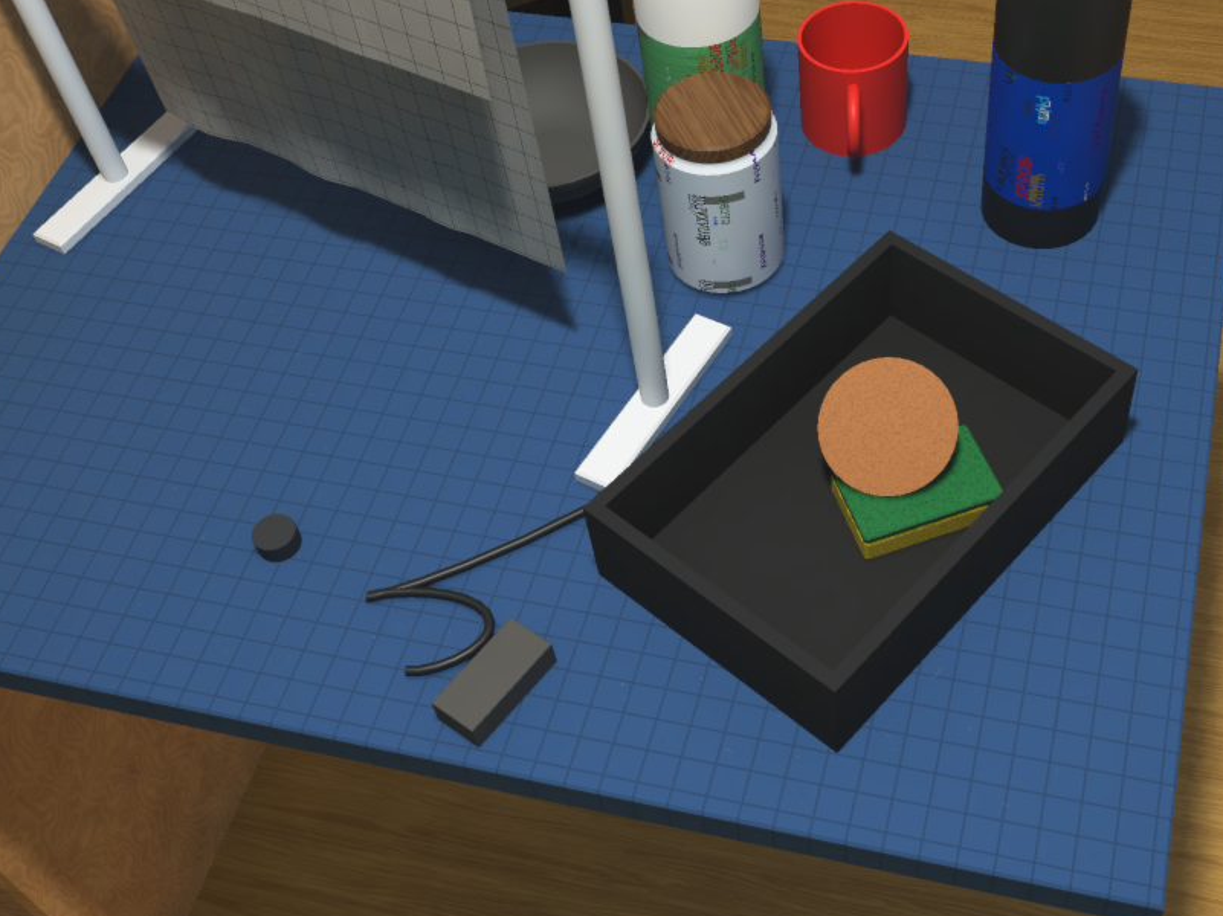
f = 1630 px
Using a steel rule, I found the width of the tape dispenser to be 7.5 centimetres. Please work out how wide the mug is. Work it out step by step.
Depth ≈ 122.8 cm
Edges: (799, 80), (906, 80)
Apparent span = 906 − 799 = 107 px
Actual span = depth × apparent span ÷ focal length = 122.8 × 107 ÷ 1630 = 8.1 cm
